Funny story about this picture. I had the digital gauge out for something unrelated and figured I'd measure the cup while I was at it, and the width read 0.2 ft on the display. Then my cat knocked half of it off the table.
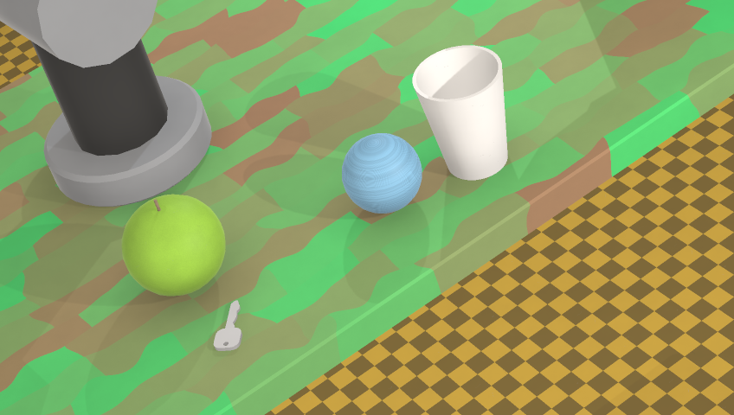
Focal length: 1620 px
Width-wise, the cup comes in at 0.2 ft.
